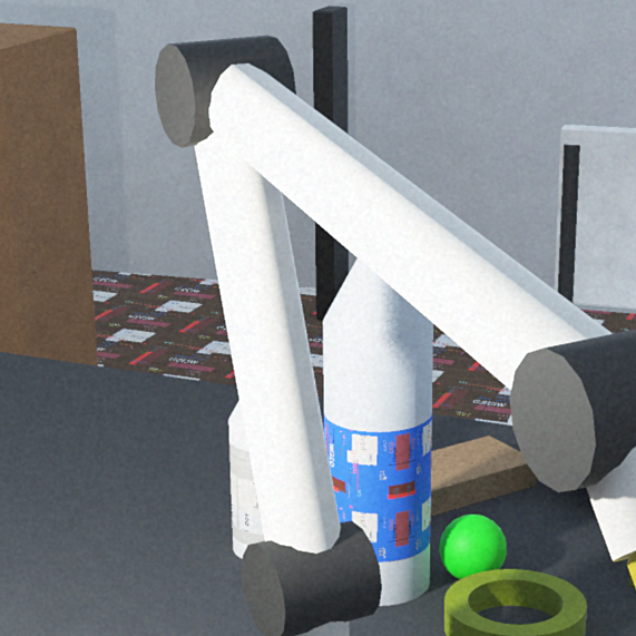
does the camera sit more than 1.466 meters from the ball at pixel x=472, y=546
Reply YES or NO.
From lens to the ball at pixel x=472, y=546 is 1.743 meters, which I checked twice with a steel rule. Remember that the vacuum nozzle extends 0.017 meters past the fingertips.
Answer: YES
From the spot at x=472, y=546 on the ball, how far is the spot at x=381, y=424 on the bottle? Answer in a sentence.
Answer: Between the spot at x=472, y=546 on the ball and the spot at x=381, y=424 on the bottle, the distance is 0.184 meters.
